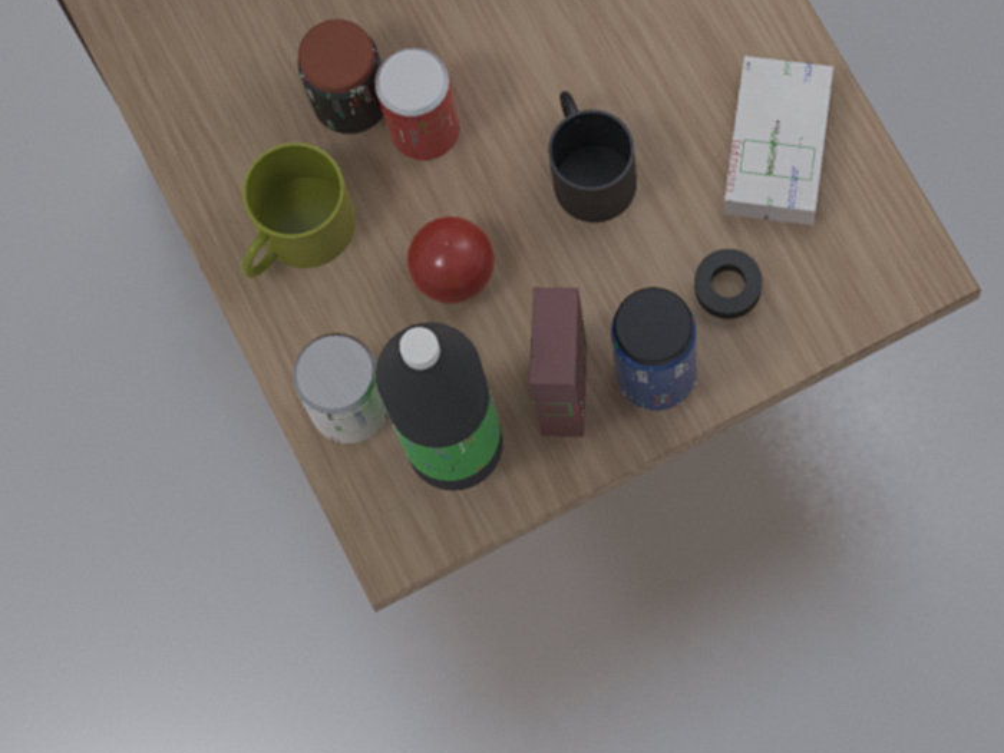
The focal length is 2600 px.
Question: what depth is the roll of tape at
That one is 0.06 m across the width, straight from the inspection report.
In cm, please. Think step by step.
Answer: Actual size ≈ 6.0 cm (given)
Endpoints: (694, 283), (760, 283)
Size in the image = 760 − 694 = 66 px
Distance from the camera = focal length × actual size ÷ size in the image = 2600 × 6.0 ÷ 66 = 236.4 cm
